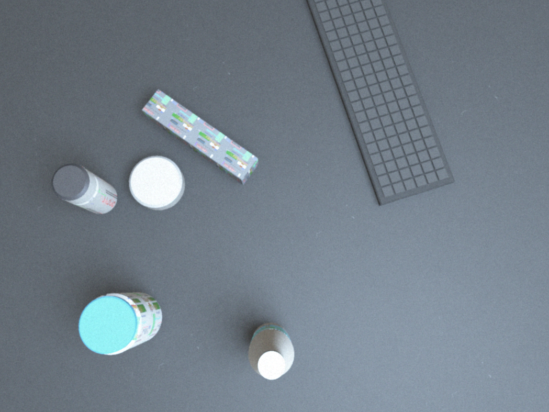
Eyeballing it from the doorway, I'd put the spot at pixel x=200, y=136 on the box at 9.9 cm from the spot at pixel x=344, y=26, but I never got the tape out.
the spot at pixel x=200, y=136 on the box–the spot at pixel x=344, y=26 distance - 31.7 cm
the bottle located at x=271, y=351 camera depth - 54.9 cm
